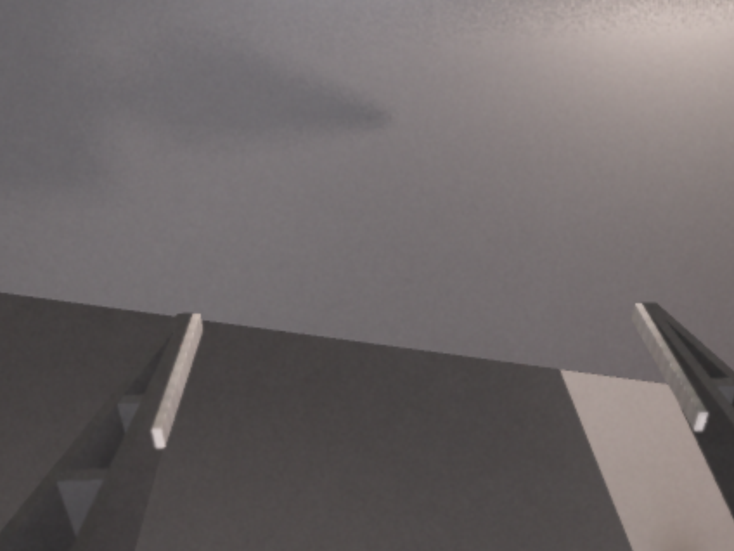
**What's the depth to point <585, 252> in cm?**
24.1

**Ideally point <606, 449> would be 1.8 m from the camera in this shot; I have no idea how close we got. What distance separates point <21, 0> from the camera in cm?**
18.5

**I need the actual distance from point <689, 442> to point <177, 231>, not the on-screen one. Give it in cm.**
176.9

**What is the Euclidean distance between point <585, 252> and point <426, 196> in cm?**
6.3

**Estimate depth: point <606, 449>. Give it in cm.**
170.7

